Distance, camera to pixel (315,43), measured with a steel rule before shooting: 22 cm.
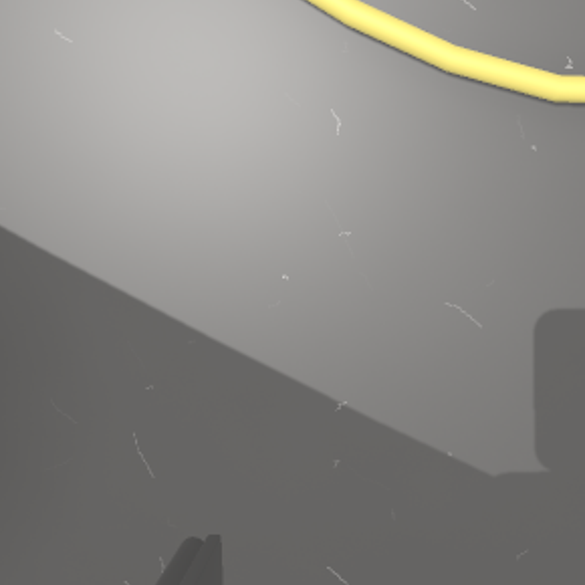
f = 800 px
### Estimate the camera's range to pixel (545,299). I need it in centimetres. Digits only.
22.1

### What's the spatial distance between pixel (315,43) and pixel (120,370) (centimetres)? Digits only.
10.8

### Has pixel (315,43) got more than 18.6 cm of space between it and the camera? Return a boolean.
true

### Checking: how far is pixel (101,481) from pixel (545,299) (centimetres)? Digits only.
13.9

